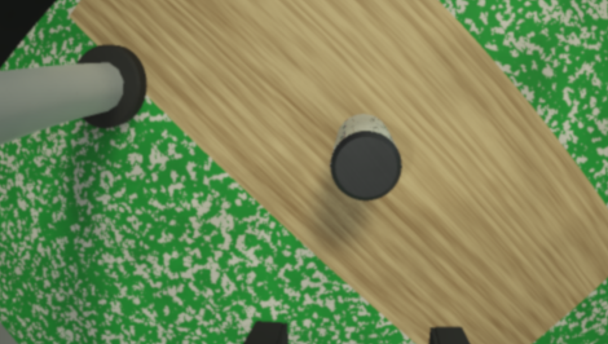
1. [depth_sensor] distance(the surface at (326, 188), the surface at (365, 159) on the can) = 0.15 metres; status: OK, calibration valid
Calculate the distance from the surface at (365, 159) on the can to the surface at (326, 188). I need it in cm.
Straight-line distance, the surface at (365, 159) on the can to the surface at (326, 188): 15 cm.
